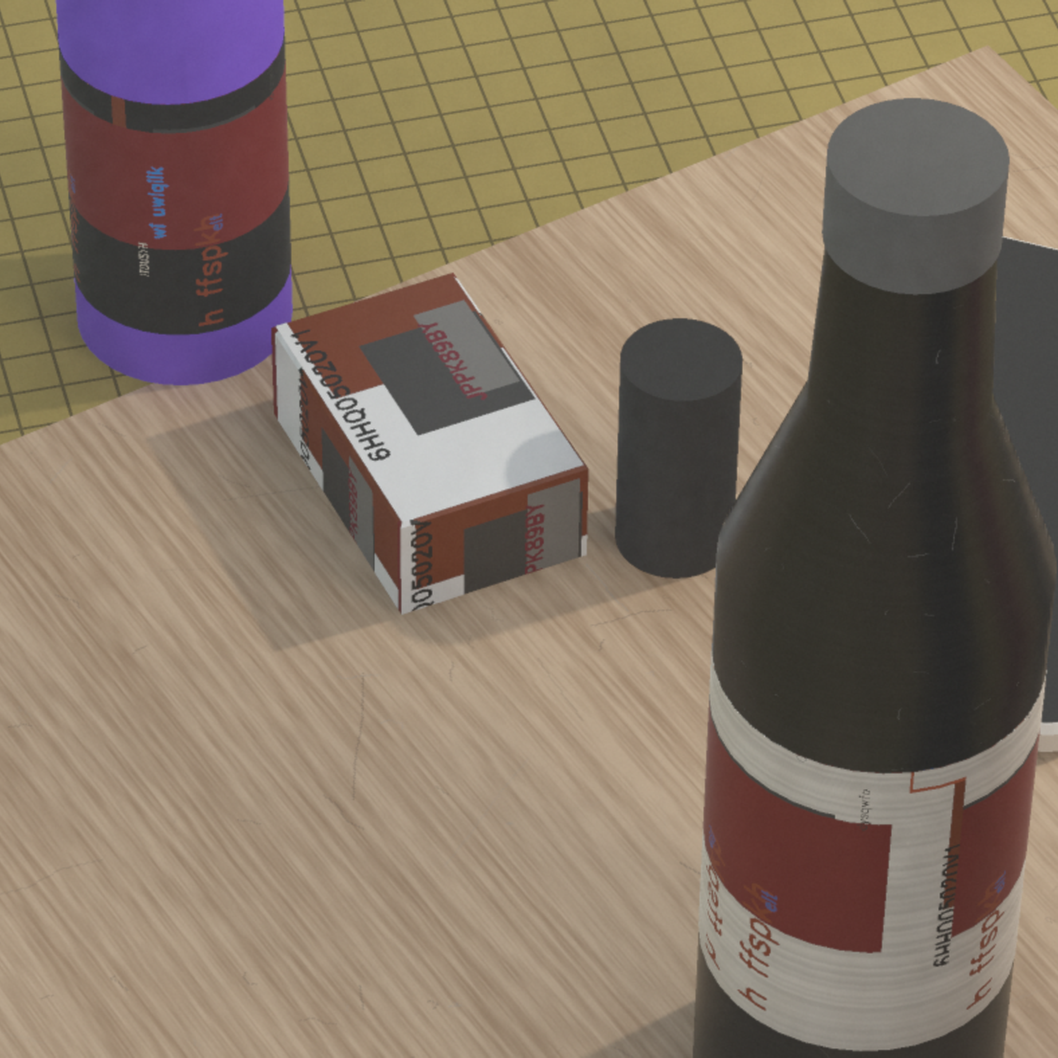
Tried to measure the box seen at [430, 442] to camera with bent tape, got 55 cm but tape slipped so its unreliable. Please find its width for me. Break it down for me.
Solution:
Depth ≈ 113.4 cm
Edge pixels: (332, 502), (527, 379)
Apparent size = sqrt((527 - 332)^2 + (502 - 379)^2) = 231 px
Focal length ≈ 5310 px
Actual size = depth * apparent size / focal length = 113.4 * 231 / 5310 = 4.9 cm
